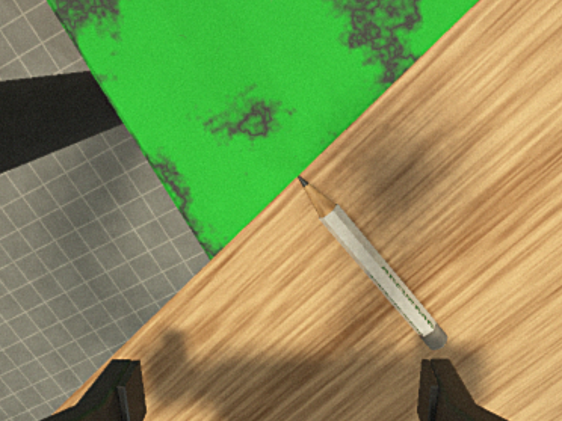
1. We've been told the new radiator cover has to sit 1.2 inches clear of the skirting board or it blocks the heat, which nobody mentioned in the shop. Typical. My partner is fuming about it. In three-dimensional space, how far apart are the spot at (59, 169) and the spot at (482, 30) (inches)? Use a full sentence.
Measured in 3D, the distance from the spot at (59, 169) to the spot at (482, 30) is 40.6 inches.
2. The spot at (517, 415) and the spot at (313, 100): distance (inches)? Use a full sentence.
As the crow flies, the spot at (517, 415) to the spot at (313, 100) is 6.1 inches.
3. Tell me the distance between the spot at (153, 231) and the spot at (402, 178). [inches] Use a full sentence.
A straight line from the spot at (153, 231) to the spot at (402, 178) would be 37.9 inches long.
